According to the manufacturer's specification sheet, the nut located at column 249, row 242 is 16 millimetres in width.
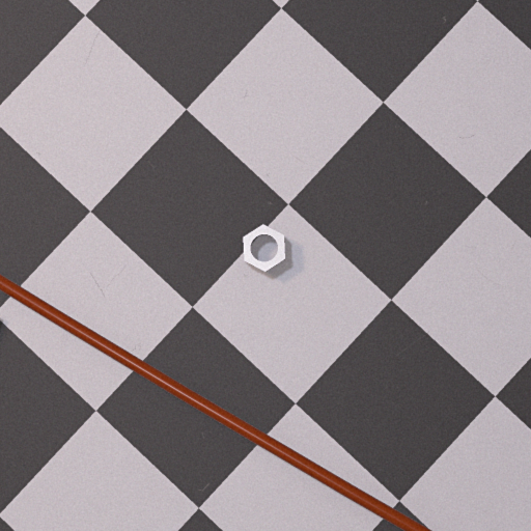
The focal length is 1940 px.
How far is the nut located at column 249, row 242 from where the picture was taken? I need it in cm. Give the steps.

True size = 1.6 cm (your figure)
Endpoints: (244, 248), (284, 248)
Size in the image = 284 − 244 = 40 px
Distance = focal length × true size ÷ size in the image = 1940 × 1.6 ÷ 40 = 77.6 cm
